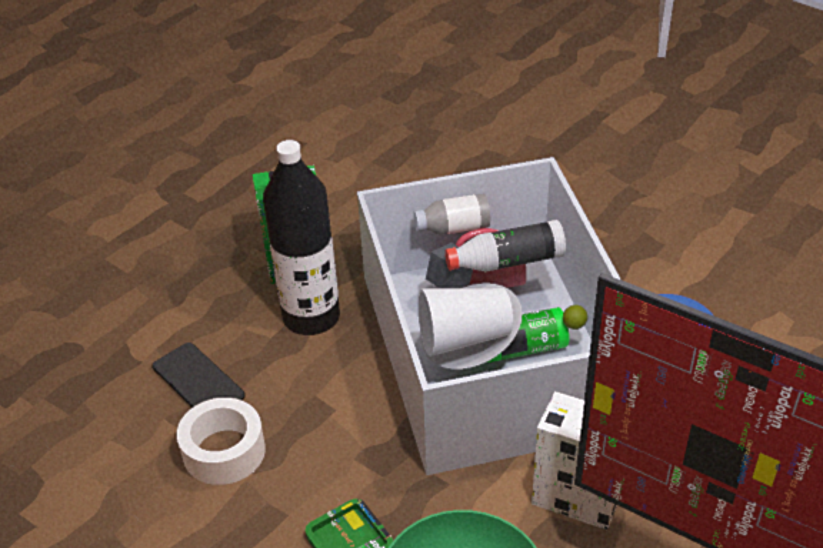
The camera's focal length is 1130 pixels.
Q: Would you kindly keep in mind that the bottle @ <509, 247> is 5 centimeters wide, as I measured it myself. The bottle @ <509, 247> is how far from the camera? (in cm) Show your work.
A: Actual size = 5.0 cm (your figure)
Edges: (501, 230), (508, 266)
Apparent size = sqrt((508 - 501)**2 + (266 - 230)**2) = 37 px
Depth = focal length * actual size / apparent size = 1130 * 5.0 / 37 = 152.7 cm
